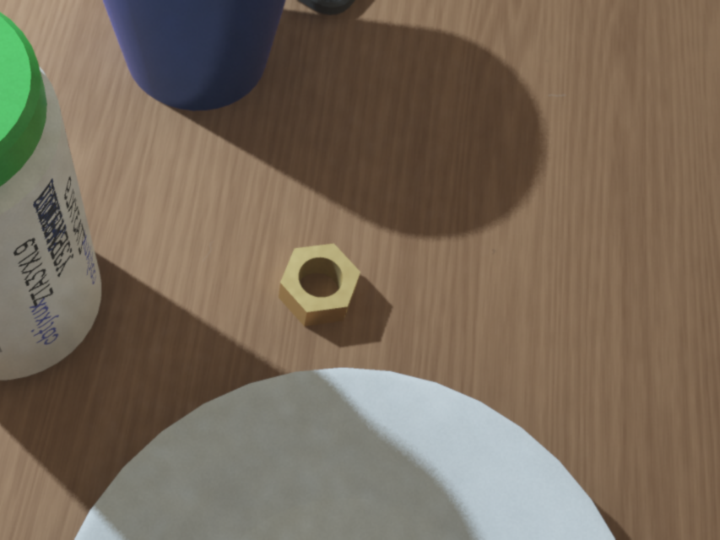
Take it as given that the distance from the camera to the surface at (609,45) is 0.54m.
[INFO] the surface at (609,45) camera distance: 0.54m
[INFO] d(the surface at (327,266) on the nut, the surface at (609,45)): 0.207m
